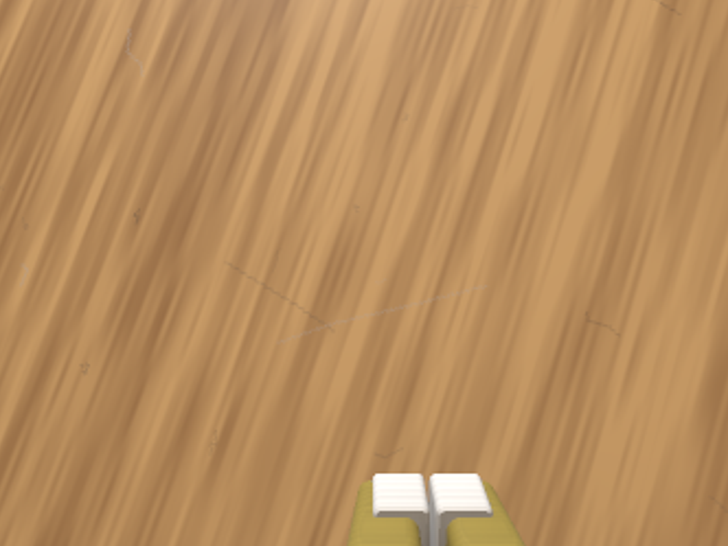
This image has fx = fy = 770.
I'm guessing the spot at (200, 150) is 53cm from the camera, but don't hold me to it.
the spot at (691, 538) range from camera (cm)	13
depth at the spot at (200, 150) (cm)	16.2
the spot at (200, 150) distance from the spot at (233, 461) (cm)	6.4
